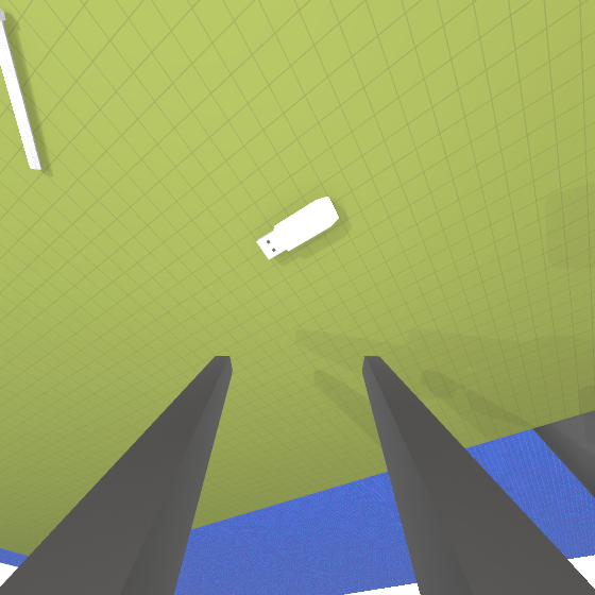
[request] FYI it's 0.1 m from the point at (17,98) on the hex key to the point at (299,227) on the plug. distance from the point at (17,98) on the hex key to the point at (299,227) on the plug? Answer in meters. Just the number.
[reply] 0.1
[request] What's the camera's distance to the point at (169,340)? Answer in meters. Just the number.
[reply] 0.13
